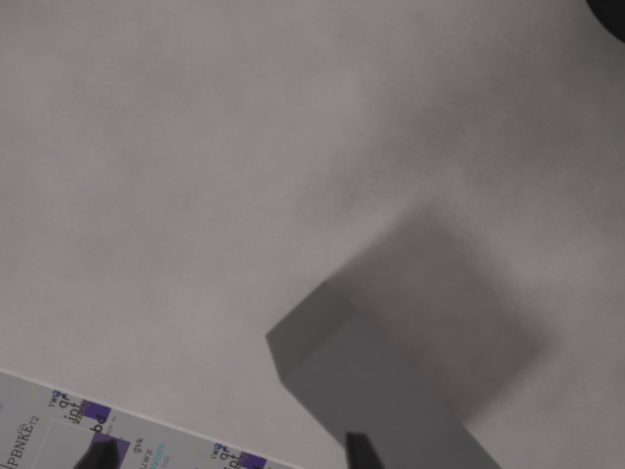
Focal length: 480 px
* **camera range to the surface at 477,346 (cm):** 15.5
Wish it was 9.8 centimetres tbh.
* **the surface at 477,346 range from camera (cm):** 15.5
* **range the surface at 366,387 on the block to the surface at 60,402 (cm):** 87.5
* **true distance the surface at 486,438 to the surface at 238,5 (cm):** 15.2
